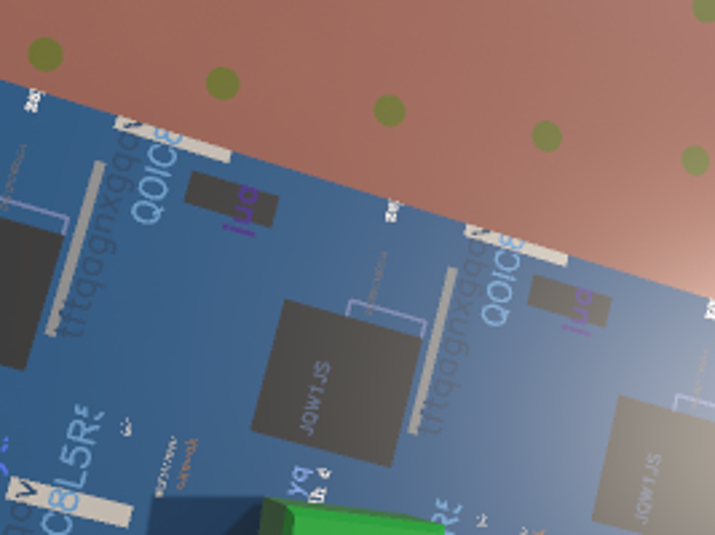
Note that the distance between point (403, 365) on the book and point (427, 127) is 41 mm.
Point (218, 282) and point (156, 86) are 34 mm apart.
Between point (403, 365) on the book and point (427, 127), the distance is 41 mm.
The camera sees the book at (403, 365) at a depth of 178 mm.
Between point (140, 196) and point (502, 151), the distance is 61 mm.
